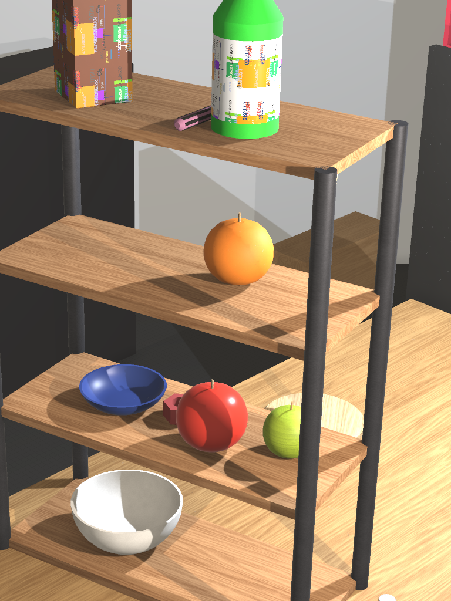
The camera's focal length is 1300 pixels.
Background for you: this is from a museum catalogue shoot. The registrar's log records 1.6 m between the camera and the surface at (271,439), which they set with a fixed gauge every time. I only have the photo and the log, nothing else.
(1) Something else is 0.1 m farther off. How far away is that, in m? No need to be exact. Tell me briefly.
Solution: Going by the figure you gave, it's 1.7 m.
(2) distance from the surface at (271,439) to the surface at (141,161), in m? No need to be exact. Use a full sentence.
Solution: As the crow flies, the surface at (271,439) to the surface at (141,161) is 2.8 m.
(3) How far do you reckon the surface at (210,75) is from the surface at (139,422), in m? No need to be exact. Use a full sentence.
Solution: The Euclidean distance from the surface at (210,75) to the surface at (139,422) measures 2.7 m.
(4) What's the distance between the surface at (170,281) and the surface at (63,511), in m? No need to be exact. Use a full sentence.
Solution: In the real scene, the surface at (170,281) and the surface at (63,511) are separated by 0.5 m, point to point.
